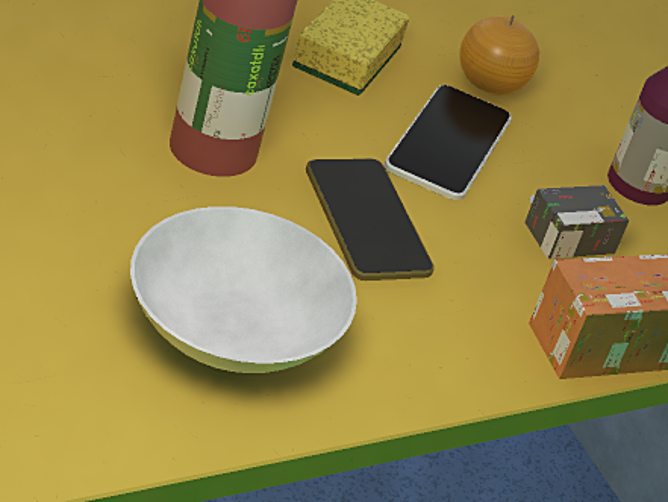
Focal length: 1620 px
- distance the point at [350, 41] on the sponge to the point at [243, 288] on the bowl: 1.1 ft
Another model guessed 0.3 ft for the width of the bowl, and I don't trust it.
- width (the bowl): 0.5 ft
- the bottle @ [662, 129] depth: 4.7 ft
